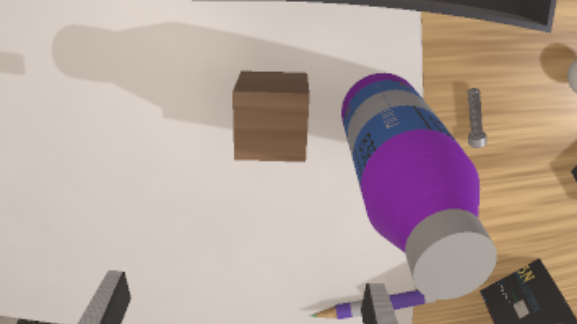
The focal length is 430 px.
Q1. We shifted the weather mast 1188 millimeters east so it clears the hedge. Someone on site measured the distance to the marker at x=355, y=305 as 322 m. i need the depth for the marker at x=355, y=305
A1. Roughly 322 millimeters. The 322 m figure must have the wrong number or unit.

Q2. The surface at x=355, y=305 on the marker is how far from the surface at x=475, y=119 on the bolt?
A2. 172 millimeters

